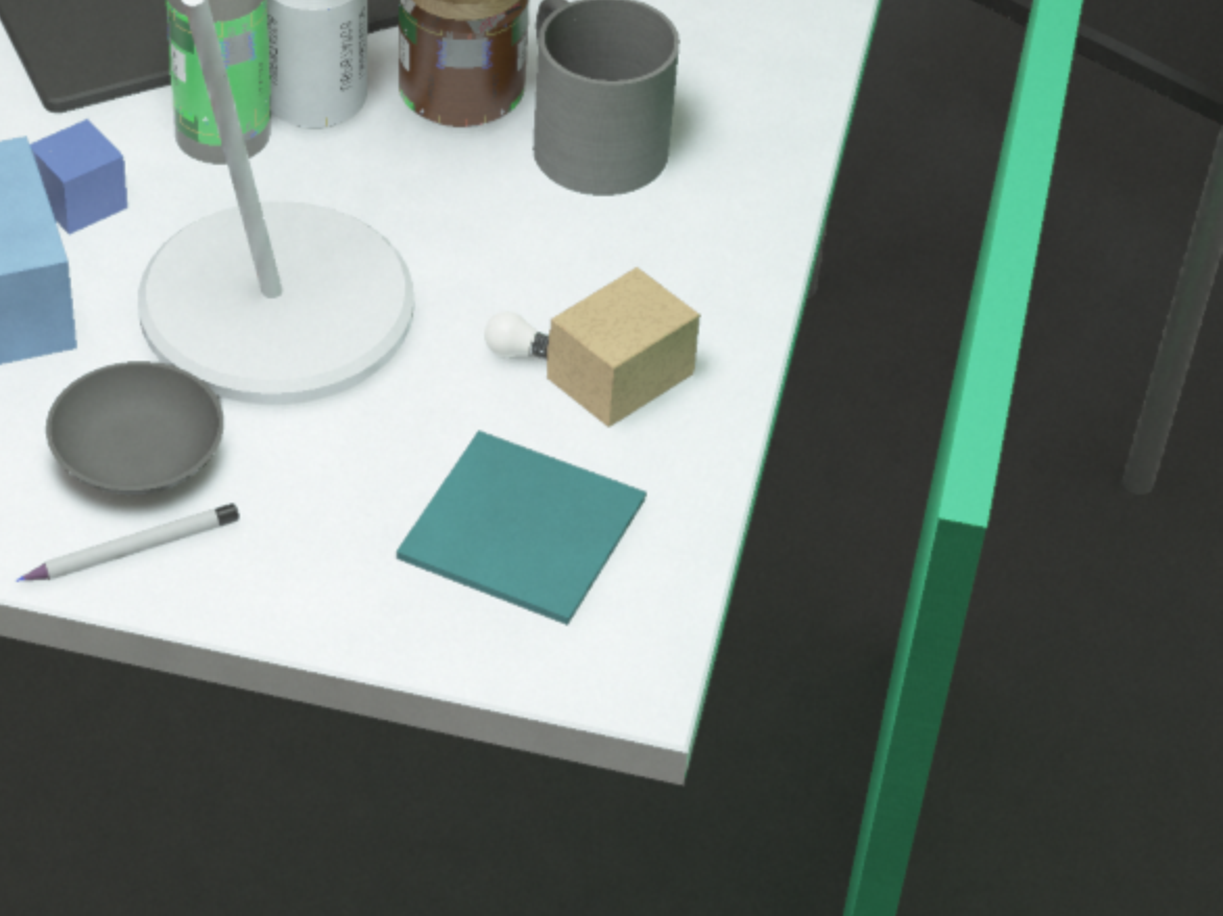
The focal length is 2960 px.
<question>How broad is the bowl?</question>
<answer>That'd be about 0.09 m.</answer>
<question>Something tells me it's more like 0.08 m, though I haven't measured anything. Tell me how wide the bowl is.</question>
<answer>About 0.09 m across.</answer>
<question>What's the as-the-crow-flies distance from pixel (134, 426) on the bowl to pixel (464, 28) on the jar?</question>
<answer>Close to 0.31 m.</answer>
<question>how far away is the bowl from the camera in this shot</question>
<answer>I'd estimate 1.58 m.</answer>
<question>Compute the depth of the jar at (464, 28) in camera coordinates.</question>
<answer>1.68 m or so.</answer>
